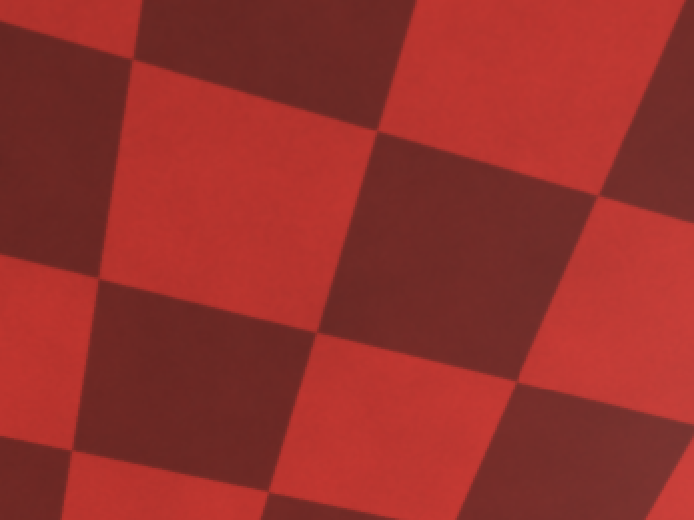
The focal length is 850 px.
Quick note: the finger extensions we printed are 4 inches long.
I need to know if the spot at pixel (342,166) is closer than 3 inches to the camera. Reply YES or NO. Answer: NO
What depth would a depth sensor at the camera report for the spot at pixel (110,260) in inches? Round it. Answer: Close to 4 inches.
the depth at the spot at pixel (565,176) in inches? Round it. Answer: That's 4 inches.
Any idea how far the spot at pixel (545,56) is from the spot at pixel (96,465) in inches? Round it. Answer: approx 3 inches
